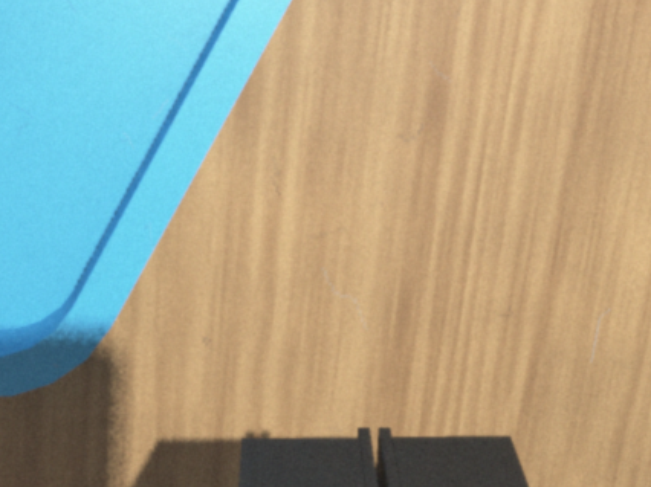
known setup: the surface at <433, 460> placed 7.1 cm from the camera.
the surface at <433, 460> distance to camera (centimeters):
7.1
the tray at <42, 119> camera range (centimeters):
8.6
